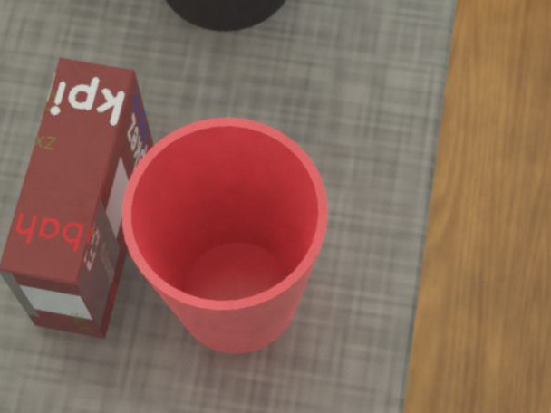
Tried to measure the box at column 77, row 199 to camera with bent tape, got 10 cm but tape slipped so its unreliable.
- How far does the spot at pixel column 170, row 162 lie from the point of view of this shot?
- 44 cm
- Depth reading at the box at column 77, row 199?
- 45 cm
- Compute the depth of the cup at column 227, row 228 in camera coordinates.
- 50 cm
